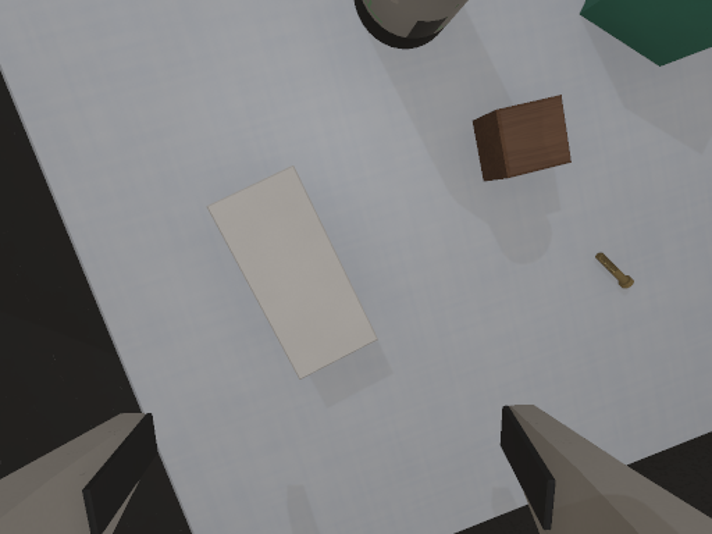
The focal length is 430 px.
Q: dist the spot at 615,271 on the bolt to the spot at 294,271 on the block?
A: 18.8cm
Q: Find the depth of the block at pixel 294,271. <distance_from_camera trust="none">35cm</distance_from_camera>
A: 19.4cm
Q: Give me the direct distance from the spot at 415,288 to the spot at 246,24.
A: 15.9cm
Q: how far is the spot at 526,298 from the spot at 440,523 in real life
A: 14.7cm
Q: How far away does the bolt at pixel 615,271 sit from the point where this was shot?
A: 25.2cm
